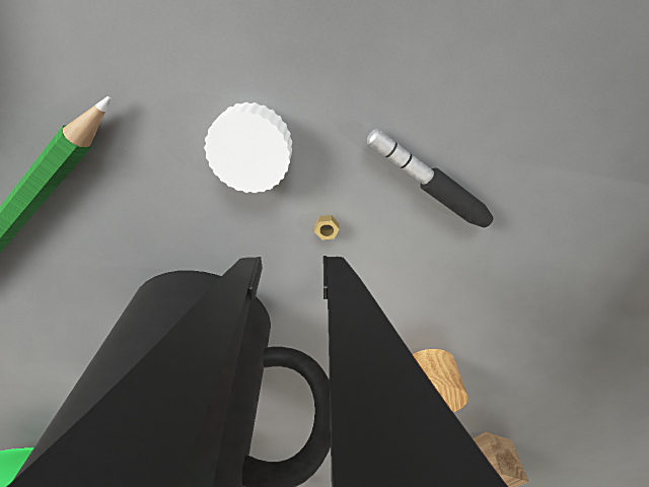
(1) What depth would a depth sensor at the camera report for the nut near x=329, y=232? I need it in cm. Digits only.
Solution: 14.9
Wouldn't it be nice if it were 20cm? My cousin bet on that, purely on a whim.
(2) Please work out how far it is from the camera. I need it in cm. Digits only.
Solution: 14.9
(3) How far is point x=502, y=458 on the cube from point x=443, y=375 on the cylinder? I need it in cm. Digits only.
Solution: 13.1
